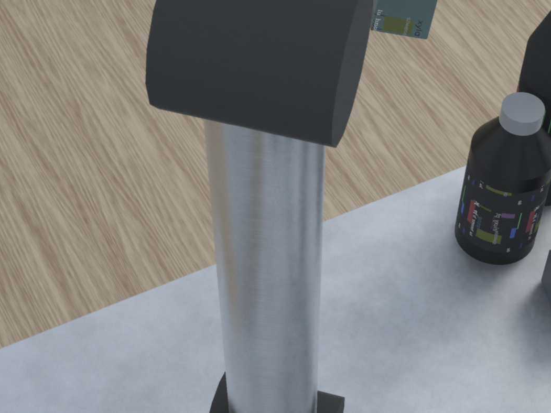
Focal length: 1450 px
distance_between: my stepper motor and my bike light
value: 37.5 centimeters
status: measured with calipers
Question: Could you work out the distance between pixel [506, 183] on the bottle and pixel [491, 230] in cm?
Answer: 5.3 centimeters

